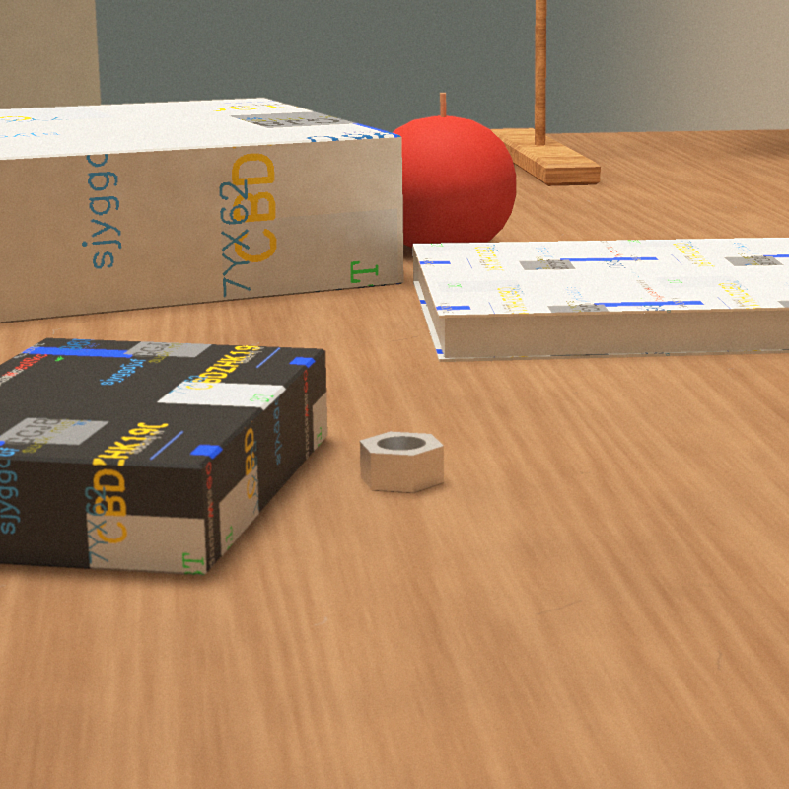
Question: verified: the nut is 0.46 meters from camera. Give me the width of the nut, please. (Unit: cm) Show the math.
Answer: Distance from the camera = 46.0 cm (from the question)
Edge pixels: (360, 462), (443, 462)
Apparent size = 443 − 360 = 83 px
Focal length ≈ 1790 px
Actual size = distance from the camera × apparent size / focal length = 46.0 × 83 / 1790 = 2.1 cm
